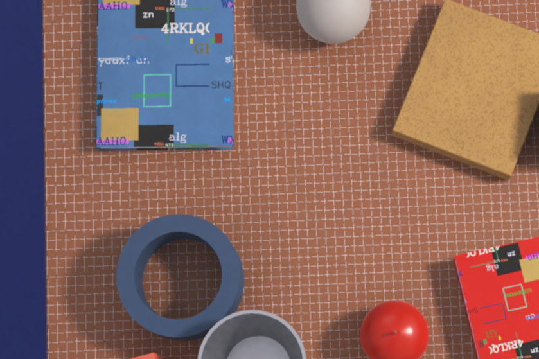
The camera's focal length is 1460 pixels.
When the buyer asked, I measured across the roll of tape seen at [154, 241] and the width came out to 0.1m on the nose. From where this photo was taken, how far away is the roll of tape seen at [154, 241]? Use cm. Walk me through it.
Real size = 10.0 cm (as stated)
Edges: (130, 316), (226, 238)
Apparent size = sqrt((226 - 130)^2 + (316 - 238)^2) = 124 px
Distance from the camera = focal length * real size / apparent size = 1460 * 10.0 / 124 = 117.7 cm
